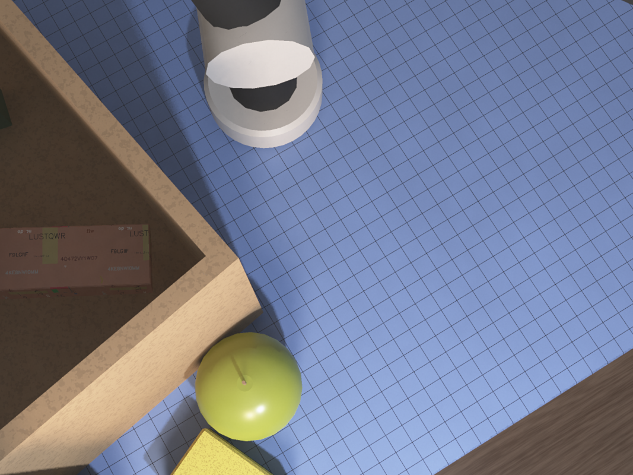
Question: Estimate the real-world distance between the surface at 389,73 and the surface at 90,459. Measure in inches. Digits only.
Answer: 15.7

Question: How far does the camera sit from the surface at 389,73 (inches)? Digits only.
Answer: 29.4

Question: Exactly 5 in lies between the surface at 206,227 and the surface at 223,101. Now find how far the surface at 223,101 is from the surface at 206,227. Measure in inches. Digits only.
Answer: 5

